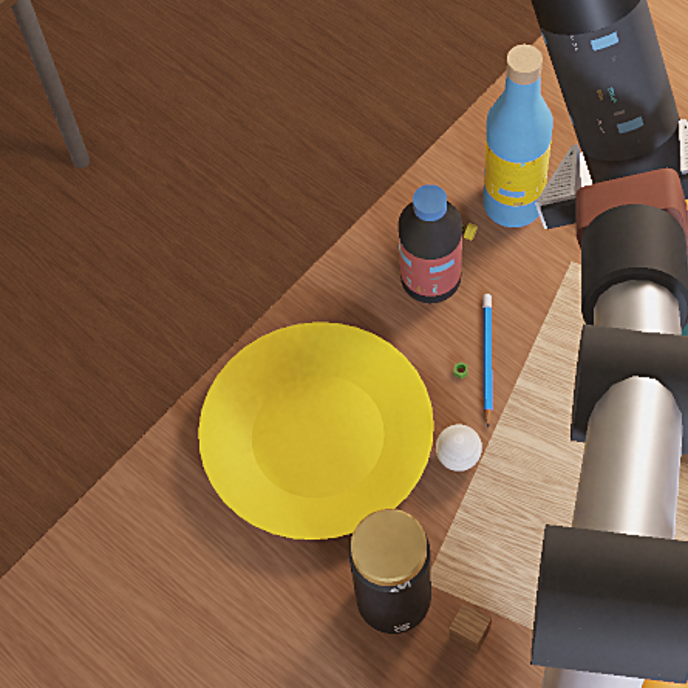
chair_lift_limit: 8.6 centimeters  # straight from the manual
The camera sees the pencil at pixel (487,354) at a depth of 138 centimeters.
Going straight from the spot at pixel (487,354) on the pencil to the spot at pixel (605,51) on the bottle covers 43 centimeters.
